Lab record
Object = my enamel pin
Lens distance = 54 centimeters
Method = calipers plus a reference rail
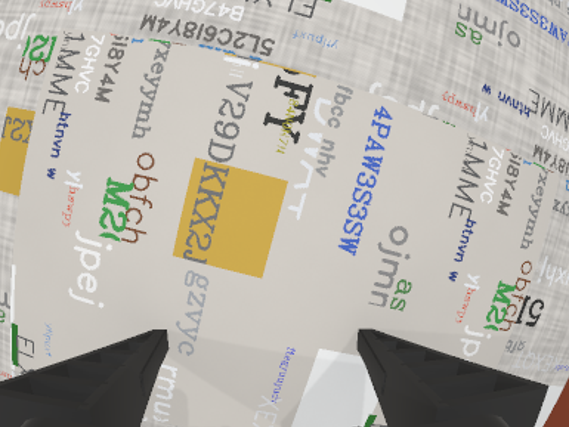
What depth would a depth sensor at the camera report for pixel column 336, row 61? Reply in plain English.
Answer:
About 14.7 centimeters from the camera.
